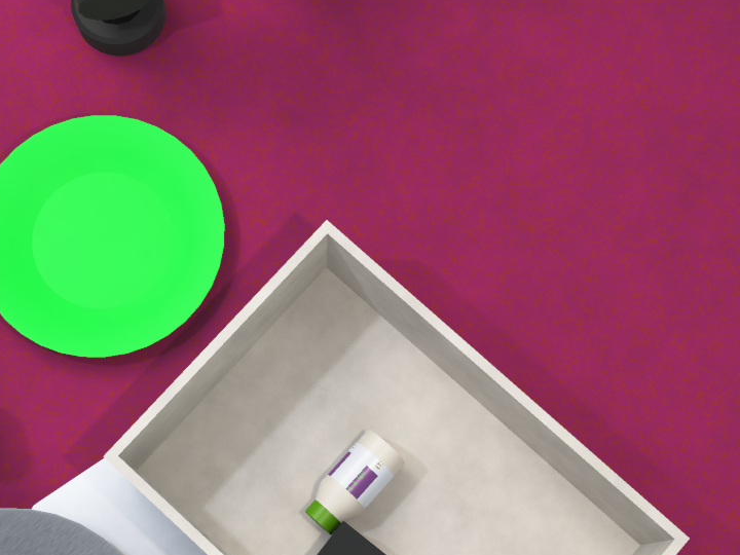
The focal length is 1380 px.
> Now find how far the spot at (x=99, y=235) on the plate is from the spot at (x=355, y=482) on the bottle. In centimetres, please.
32.2 cm or so.
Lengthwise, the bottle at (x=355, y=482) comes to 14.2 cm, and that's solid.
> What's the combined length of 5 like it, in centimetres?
It works out to 71 cm.
